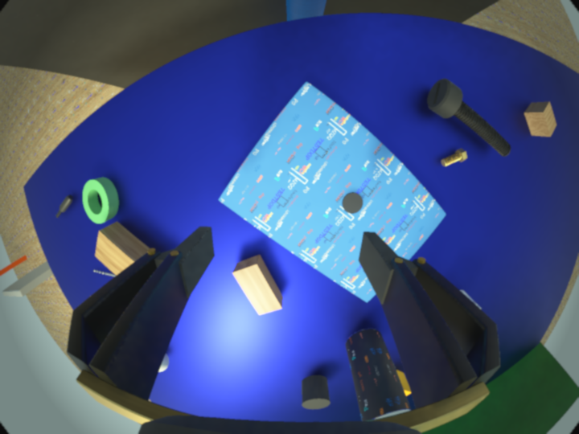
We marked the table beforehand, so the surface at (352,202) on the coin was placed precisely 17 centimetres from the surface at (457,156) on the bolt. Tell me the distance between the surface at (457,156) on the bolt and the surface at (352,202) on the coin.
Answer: 17 centimetres
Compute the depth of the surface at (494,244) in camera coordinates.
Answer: That's 28.4 centimetres.
